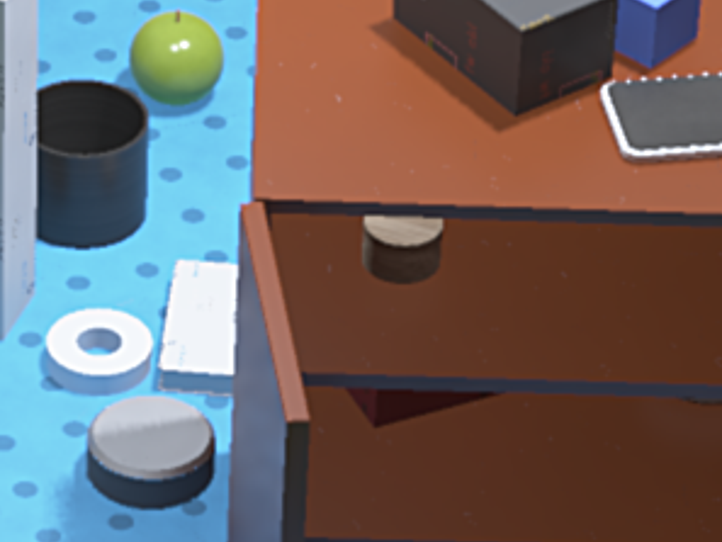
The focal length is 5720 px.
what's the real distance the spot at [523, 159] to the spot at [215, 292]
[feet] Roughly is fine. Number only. 2
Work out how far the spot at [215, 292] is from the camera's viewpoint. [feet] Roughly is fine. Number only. 13
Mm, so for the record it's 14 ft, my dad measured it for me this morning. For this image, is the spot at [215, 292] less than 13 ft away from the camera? No.
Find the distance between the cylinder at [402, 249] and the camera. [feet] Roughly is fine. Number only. 13
